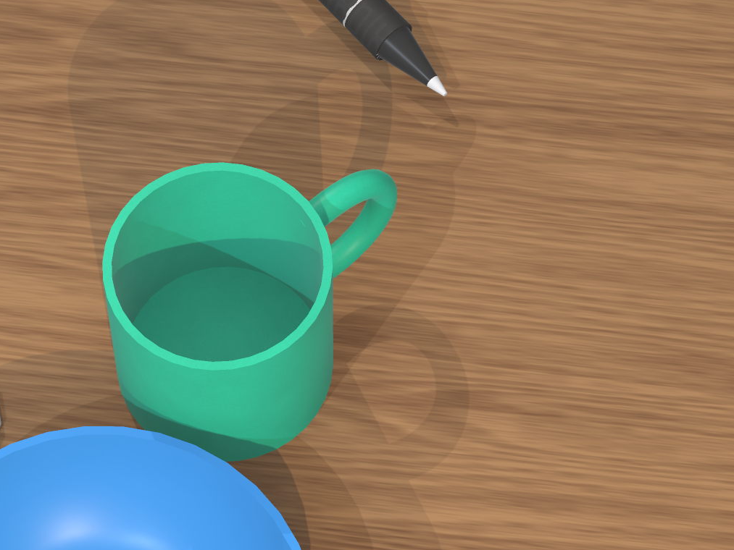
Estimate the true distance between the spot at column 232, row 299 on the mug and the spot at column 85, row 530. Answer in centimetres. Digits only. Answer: 10
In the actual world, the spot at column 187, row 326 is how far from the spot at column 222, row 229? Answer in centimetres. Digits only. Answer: 3.9
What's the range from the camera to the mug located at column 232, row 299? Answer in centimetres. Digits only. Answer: 118
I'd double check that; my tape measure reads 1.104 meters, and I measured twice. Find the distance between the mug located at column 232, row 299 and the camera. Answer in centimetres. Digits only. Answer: 110.4
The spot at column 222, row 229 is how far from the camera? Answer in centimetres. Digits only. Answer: 108.4
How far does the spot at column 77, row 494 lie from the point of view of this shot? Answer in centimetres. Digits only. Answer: 106.1
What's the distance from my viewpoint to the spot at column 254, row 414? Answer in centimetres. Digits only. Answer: 105.3
